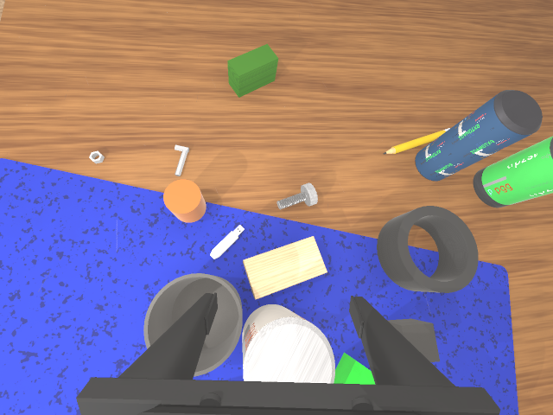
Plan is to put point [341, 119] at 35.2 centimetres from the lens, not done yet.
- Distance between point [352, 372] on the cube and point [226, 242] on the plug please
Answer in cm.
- ~19.1 centimetres
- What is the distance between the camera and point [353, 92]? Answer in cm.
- ~40.8 centimetres
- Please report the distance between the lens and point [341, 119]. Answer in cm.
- ~39 centimetres
